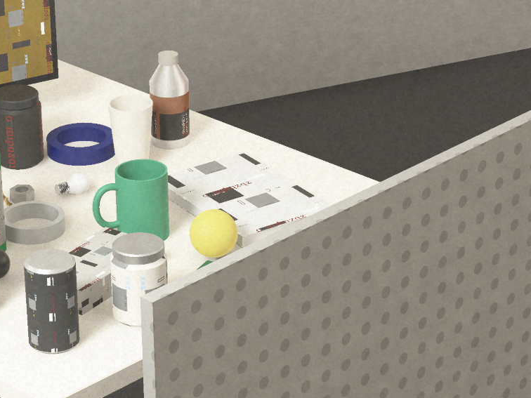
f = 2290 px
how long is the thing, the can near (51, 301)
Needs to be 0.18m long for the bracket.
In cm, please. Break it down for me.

Depth ≈ 292.3 cm
Endpoints: (48, 249), (54, 353)
Apparent size = √((54 - 48)² + (353 - 249)²) = 104 px
True size = depth · apparent size / focal length = 292.3 · 104 / 2290 = 13.3 cm
